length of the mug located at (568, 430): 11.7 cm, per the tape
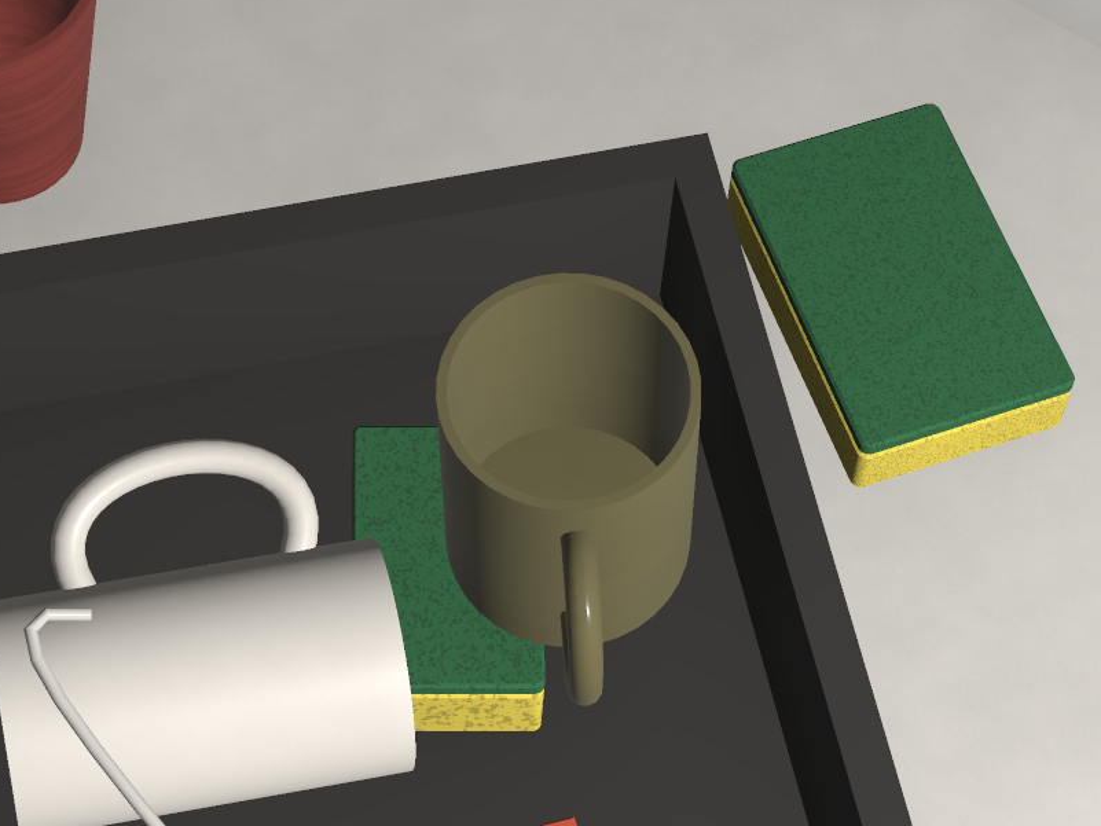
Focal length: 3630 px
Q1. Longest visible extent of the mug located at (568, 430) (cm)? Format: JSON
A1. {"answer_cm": 11.7}

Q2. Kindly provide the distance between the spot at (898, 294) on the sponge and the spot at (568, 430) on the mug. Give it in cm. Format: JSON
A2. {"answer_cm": 12.1}

